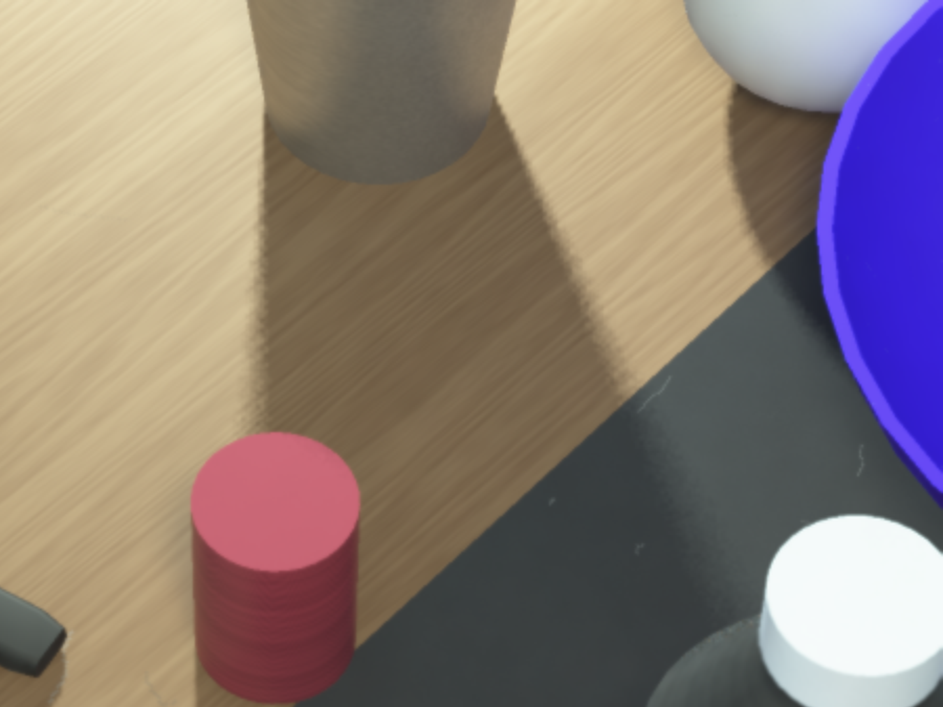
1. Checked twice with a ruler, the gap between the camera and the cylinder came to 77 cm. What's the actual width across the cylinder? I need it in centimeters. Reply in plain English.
2.9 cm
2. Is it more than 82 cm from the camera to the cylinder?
No.
